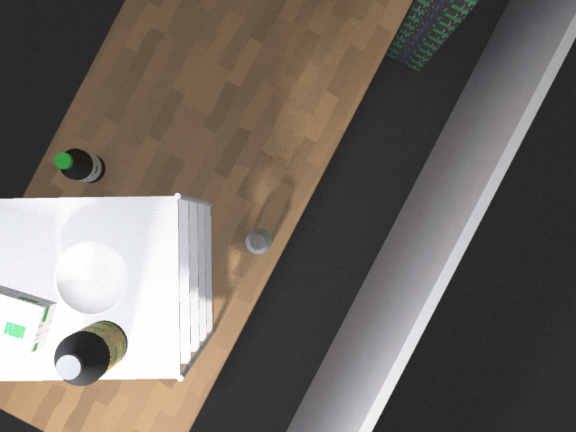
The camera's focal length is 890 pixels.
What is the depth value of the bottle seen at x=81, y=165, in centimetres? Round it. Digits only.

166

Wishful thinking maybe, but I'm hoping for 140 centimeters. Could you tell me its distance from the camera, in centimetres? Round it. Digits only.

166

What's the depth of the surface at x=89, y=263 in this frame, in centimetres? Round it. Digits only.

128

